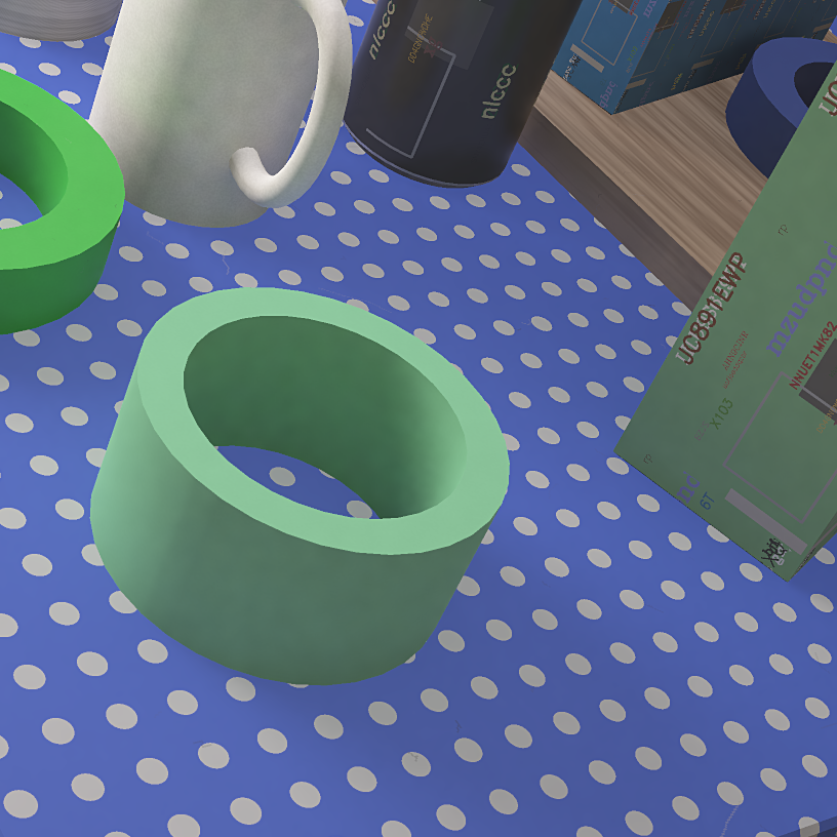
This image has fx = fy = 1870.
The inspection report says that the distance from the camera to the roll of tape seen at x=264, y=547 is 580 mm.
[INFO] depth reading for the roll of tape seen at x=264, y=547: 580 mm
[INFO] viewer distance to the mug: 756 mm
